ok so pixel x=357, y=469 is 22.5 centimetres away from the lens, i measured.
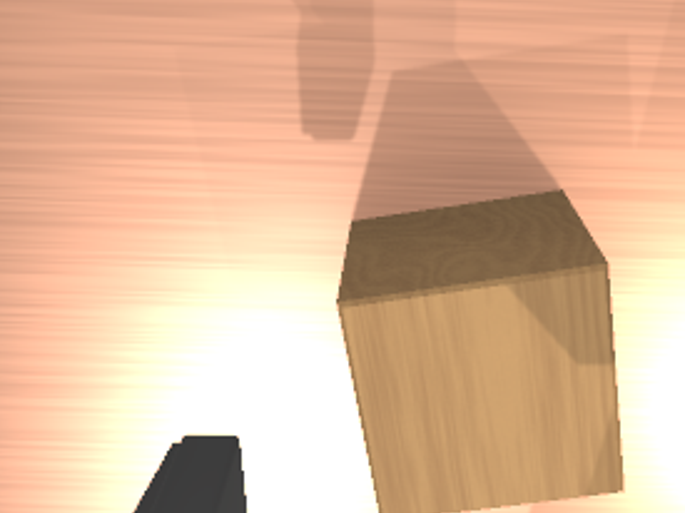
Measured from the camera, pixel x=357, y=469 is 22.5 centimetres away.
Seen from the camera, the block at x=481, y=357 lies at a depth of 15.7 centimetres.
